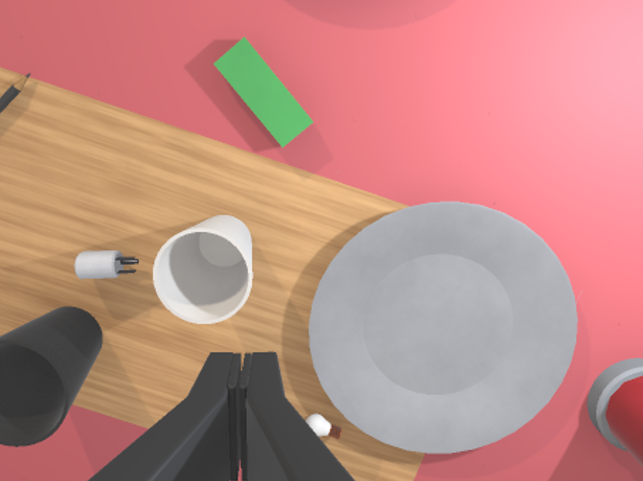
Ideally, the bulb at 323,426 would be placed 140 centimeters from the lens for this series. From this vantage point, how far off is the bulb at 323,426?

54.7 centimeters.

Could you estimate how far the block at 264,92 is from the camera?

47 centimeters.

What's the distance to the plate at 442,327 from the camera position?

54.1 centimeters.

